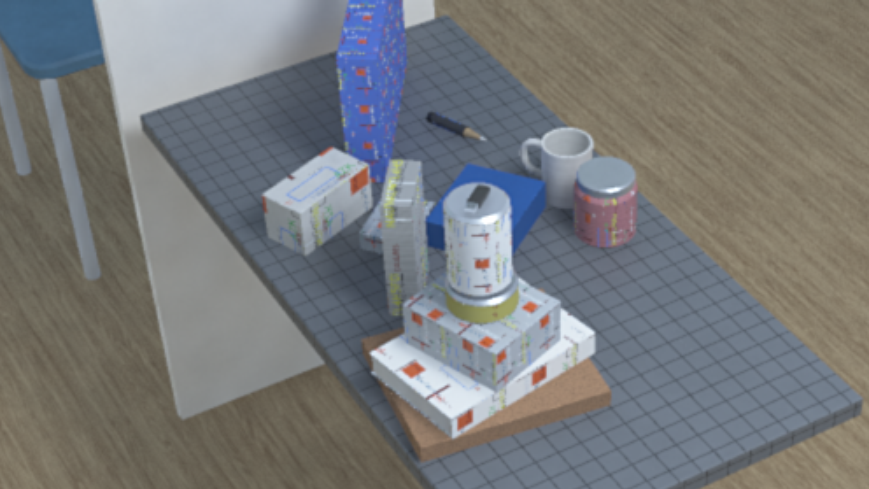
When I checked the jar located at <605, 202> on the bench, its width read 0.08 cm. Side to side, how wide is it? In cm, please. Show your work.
0.08 cm can't be right, so I'll go by the picture.
Distance ≈ 235.5 cm
Edge pixels: (575, 202), (636, 202)
Apparent size = 636 − 575 = 61 px
Focal length ≈ 1850 px
Actual size = distance × apparent size / focal length = 235.5 × 61 / 1850 = 7.8 cm
